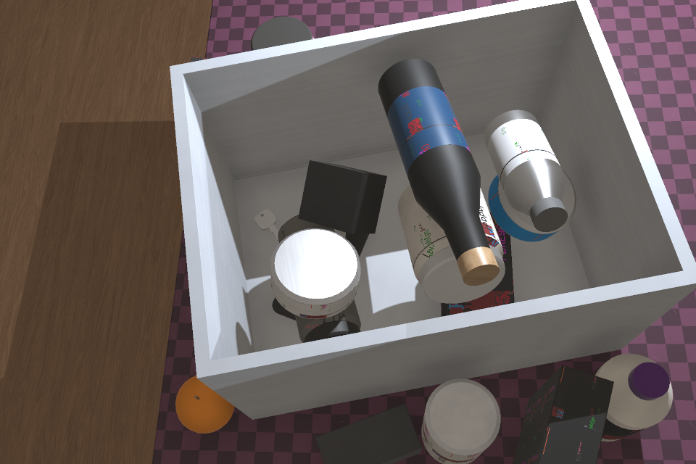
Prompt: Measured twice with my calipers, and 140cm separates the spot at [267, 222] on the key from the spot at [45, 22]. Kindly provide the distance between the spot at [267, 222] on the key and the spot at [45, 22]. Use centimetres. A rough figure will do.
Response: 140cm

